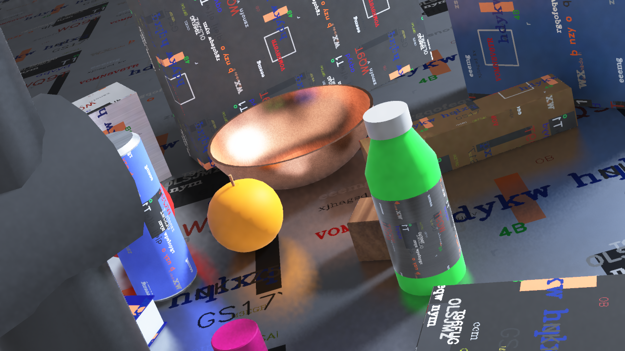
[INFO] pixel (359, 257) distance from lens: 66 cm
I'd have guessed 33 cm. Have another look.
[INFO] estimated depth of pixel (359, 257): 66 cm
